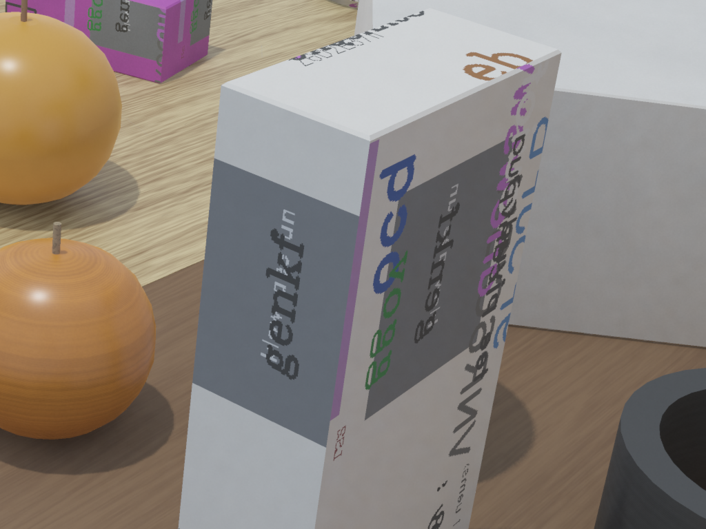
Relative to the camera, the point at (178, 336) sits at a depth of 589 millimeters.
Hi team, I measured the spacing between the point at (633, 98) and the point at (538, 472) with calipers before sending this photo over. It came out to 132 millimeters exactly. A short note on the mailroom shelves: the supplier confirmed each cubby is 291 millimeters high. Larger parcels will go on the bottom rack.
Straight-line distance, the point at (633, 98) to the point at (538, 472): 132 millimeters.
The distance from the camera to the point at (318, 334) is 330 millimeters.
